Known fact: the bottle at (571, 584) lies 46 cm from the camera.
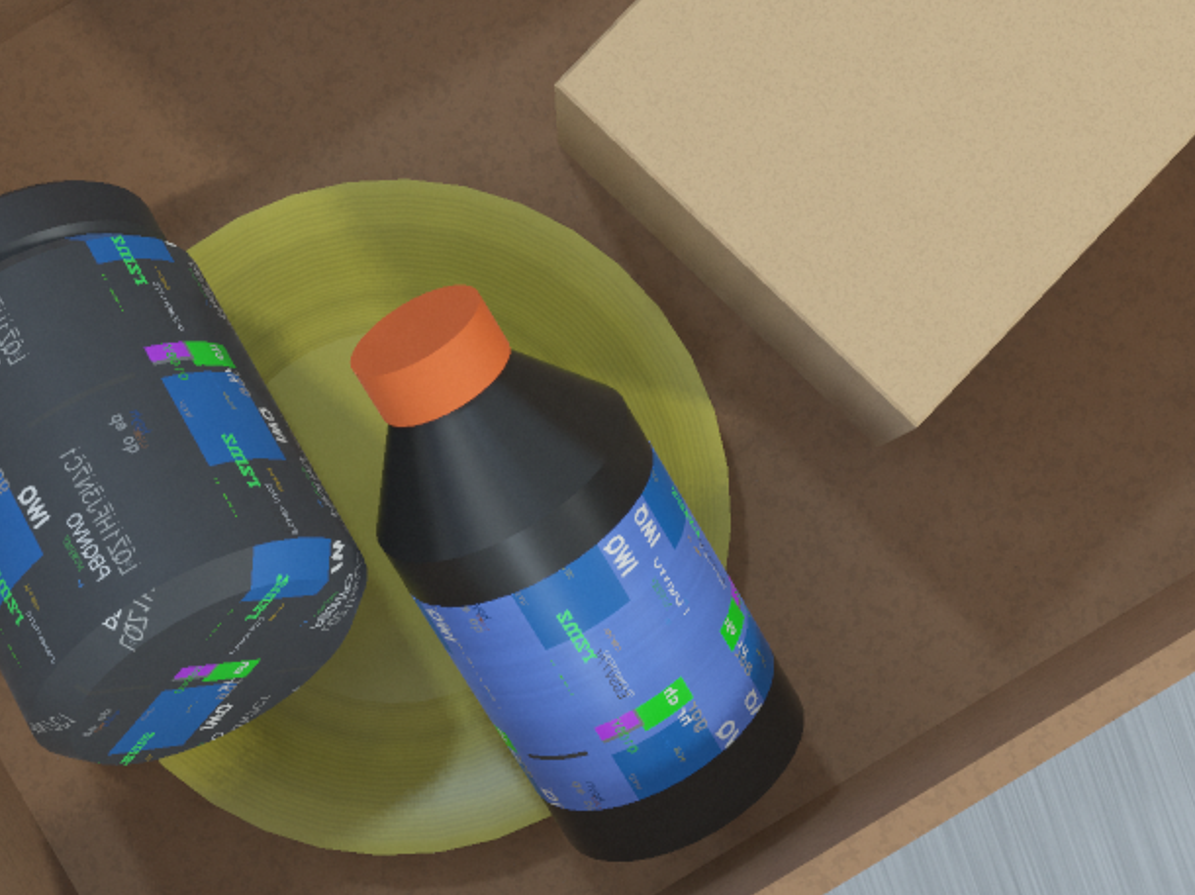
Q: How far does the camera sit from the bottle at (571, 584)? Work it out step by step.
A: Depth = 46.0 cm (your figure)
So the depth is 46.0 cm.
